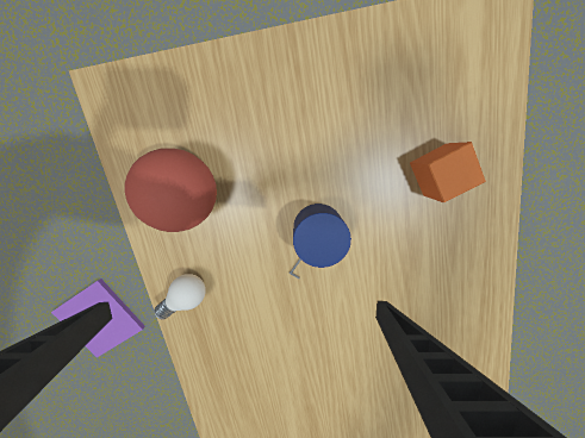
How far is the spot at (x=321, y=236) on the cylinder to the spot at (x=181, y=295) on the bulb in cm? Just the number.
13.8
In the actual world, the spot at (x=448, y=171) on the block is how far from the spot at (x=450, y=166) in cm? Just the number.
0.5
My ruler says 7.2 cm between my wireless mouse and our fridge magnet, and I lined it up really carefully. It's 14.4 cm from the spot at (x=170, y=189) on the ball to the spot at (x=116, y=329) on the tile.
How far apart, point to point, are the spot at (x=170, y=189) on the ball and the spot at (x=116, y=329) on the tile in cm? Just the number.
14.4
